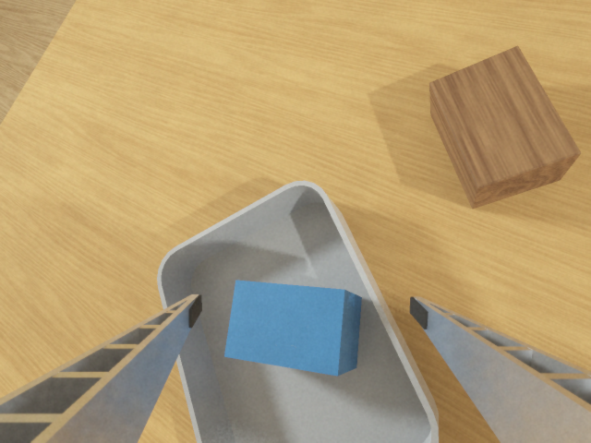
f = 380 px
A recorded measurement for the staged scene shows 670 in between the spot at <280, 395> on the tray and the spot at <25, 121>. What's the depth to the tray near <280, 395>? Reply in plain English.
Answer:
Roughly 9 in from the viewpoint.
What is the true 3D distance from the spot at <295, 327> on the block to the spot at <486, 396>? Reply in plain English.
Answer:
My estimate is 4 in.
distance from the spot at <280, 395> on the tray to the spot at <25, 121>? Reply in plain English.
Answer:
About 14.9 in, going by the photo. Is 670 in a typo?
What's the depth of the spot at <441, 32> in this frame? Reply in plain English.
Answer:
10.1 in.
